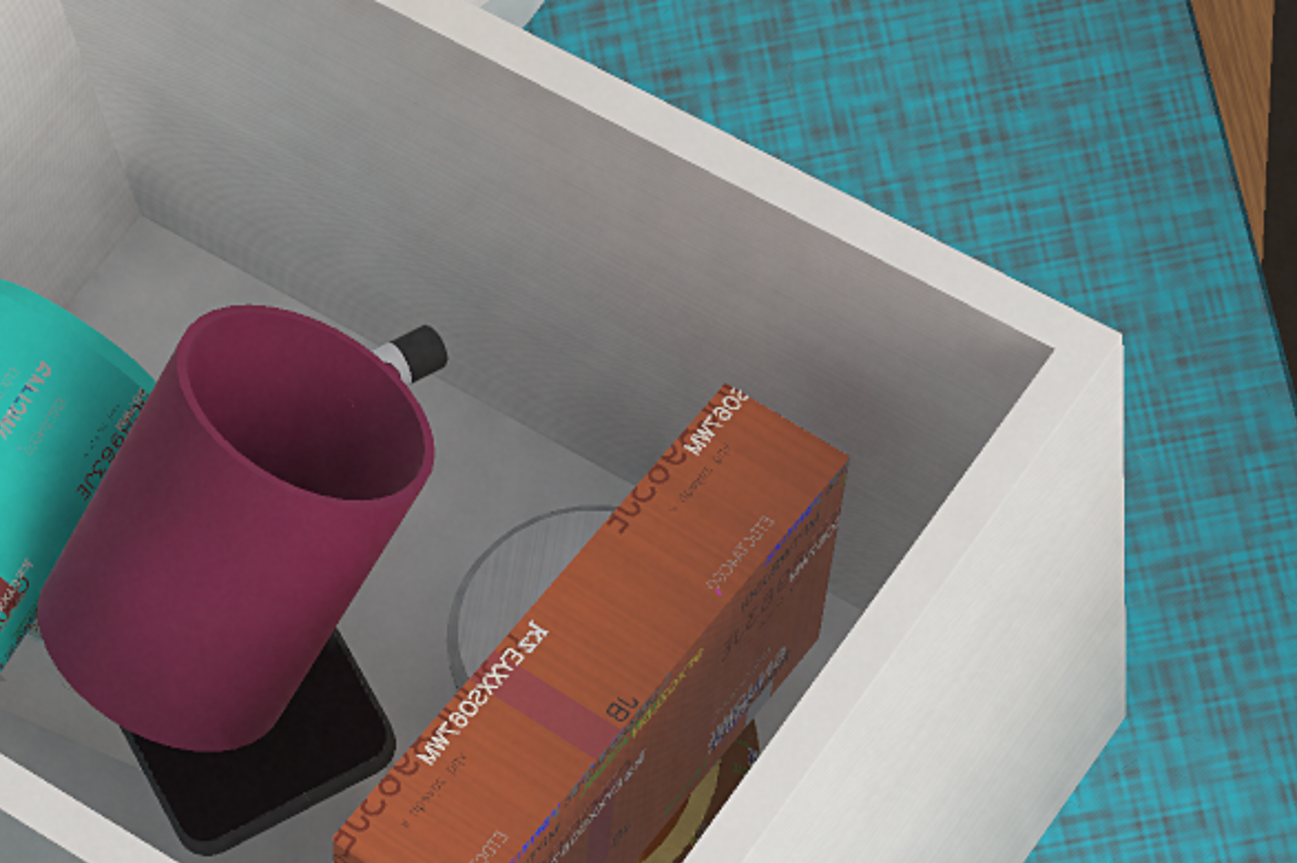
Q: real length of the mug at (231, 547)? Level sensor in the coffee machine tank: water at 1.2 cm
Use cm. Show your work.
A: Depth ≈ 119.4 cm
Edges: (116, 722), (347, 337)
Span in pixels = √((347 - 116)² + (722 - 337)²) = 449 px
Focal length ≈ 4380 px
Real span = depth · span in pixels / focal length = 119.4 · 449 / 4380 = 12.2 cm
